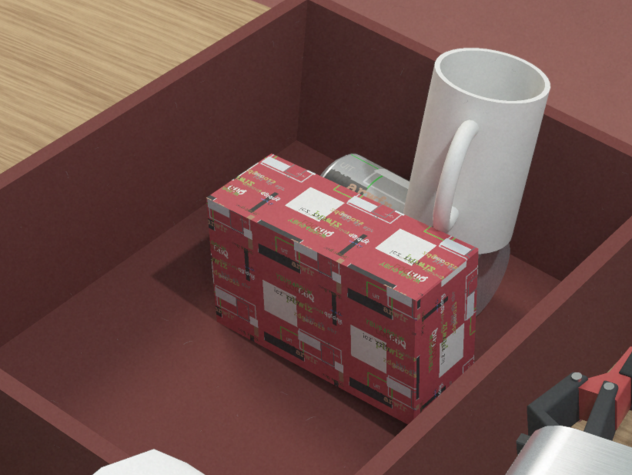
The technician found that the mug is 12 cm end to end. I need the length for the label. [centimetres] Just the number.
12
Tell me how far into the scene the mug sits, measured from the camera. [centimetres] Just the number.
99.9
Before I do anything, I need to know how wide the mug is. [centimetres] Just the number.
7.1
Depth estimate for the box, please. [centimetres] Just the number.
98.8
